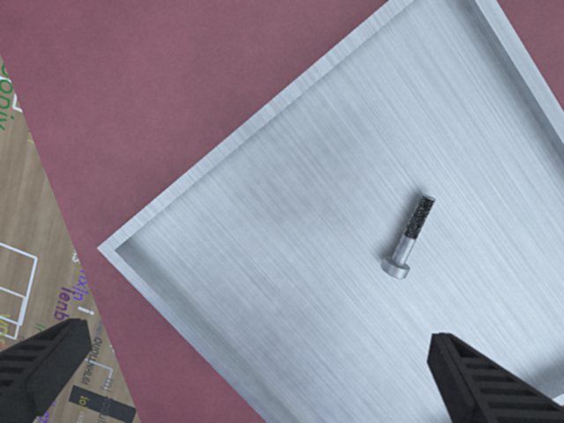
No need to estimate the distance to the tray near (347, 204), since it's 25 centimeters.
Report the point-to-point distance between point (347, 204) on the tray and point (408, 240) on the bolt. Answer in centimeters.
About 4 centimeters.
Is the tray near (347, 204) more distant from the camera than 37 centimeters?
No.
